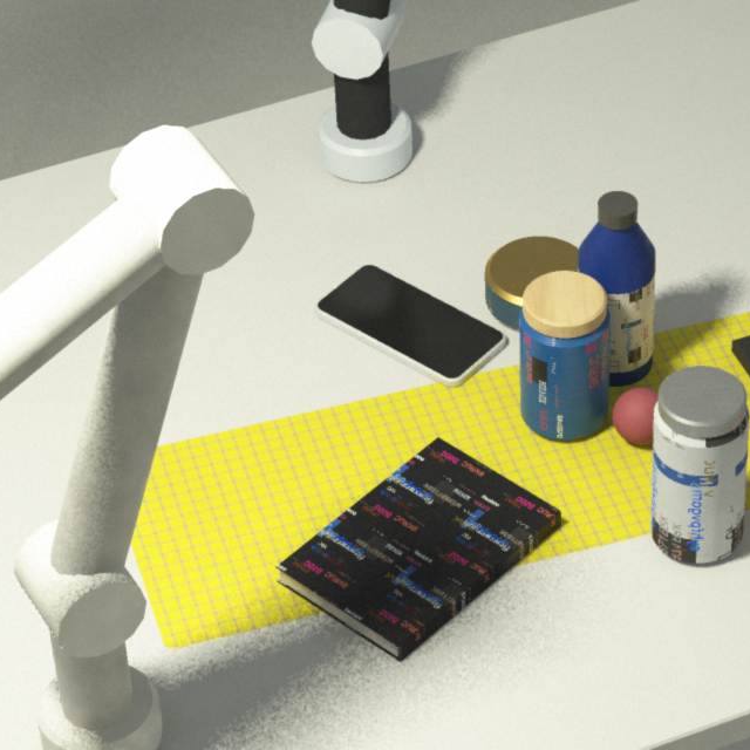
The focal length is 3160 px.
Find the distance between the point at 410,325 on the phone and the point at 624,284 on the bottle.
Estimated: 20 centimeters.

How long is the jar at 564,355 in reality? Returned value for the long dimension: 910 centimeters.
I think there's been a mix-up: it looks like 13 centimeters, not 910 centimeters.

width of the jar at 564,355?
That'd be about 7 centimeters.

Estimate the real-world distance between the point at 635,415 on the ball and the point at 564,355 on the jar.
~8 centimeters

